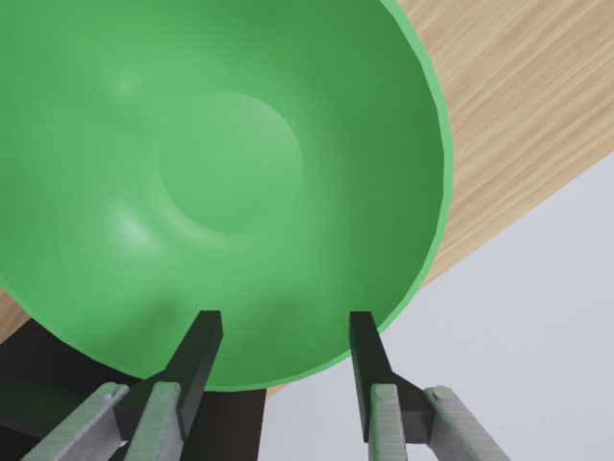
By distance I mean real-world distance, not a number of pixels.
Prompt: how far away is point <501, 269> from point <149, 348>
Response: roughly 180 millimetres

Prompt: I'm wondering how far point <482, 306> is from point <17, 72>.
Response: It's about 234 millimetres.

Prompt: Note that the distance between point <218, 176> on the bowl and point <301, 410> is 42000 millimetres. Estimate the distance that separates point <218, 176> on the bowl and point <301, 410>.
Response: It looks closer to 162 millimetres, so I'd double-check that 42000 millimetres.

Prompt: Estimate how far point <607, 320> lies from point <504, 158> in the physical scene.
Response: That's roughly 122 millimetres.

